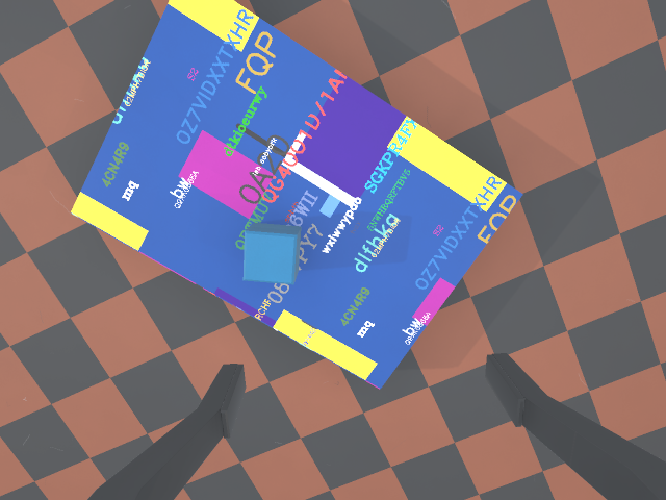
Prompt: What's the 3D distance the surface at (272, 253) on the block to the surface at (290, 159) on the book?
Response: In the real scene, the surface at (272, 253) on the block and the surface at (290, 159) on the book are separated by 50 mm, point to point.

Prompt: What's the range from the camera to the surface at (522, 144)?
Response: The camera is separated from the surface at (522, 144) by 219 mm.

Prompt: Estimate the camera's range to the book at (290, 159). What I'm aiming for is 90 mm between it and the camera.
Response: The range from the camera to the book at (290, 159) is 201 mm.

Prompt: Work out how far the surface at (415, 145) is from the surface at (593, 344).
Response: The straight-line distance between the surface at (415, 145) and the surface at (593, 344) is 169 mm.

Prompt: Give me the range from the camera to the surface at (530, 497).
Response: The camera sees the surface at (530, 497) at a depth of 273 mm.

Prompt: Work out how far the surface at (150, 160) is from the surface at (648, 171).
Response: Measured point to point, the surface at (150, 160) and the surface at (648, 171) are 269 mm apart.

